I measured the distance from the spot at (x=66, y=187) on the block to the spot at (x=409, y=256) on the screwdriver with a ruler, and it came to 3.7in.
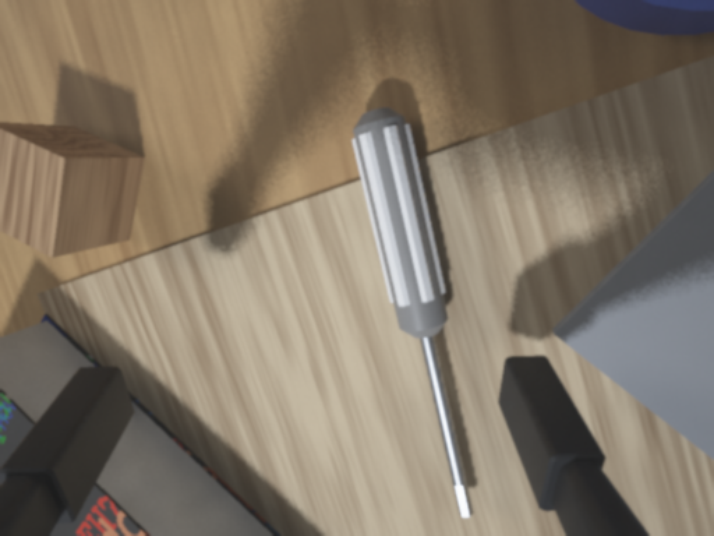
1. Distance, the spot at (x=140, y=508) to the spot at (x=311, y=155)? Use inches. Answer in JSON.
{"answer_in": 4.7}
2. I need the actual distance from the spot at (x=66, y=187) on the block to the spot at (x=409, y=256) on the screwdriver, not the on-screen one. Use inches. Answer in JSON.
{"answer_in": 3.7}
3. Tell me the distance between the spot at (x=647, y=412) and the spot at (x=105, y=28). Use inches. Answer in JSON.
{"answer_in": 7.4}
